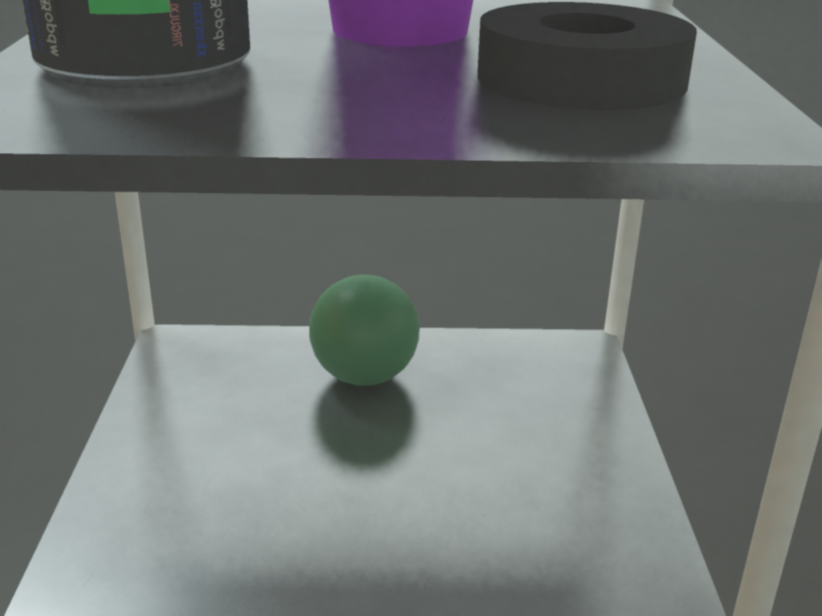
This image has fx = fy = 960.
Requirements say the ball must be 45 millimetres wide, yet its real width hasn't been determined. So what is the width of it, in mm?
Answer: That'd be about 55 millimetres.
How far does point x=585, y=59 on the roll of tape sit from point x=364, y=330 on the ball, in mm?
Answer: It's about 207 millimetres.
